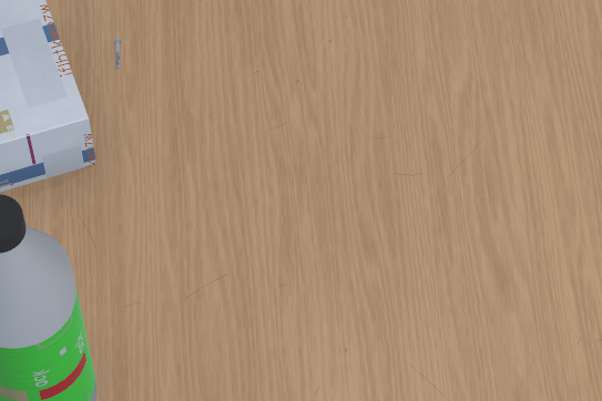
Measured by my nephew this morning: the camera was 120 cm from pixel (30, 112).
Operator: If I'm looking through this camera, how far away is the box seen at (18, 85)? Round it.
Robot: 121 cm
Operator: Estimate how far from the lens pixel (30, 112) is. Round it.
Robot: 120 cm
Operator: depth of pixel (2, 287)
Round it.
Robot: 99 cm
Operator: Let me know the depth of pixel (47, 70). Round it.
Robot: 122 cm
